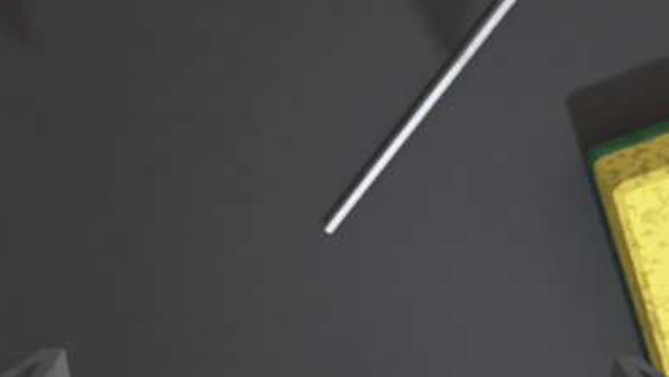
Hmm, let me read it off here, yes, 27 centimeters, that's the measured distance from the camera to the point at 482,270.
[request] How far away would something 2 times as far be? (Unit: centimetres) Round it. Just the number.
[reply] 54
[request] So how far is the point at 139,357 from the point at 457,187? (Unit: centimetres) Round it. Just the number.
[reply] 15
